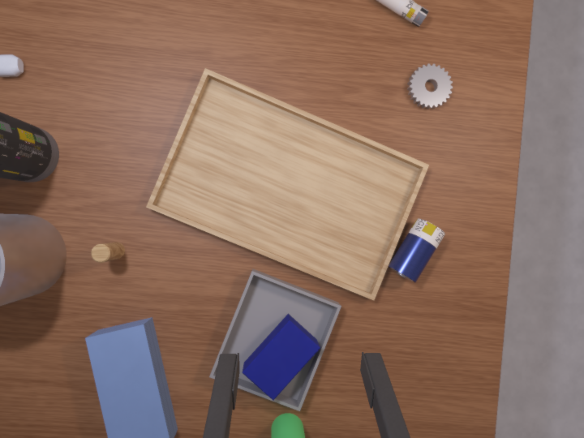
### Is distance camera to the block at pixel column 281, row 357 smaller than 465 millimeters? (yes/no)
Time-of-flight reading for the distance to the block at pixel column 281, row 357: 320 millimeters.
yes

